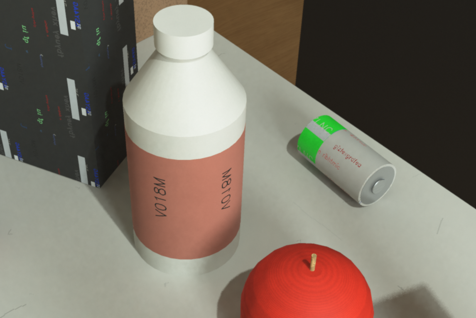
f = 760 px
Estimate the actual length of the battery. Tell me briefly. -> The true length of the battery, not its pixel size, is 68 mm.
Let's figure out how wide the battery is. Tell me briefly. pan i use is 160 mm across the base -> Edge to edge, the battery spans 32 mm.
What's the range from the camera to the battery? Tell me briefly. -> Seen from the camera, the battery lies at a depth of 491 mm.
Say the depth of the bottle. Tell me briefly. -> The range from the camera to the bottle is 388 mm.
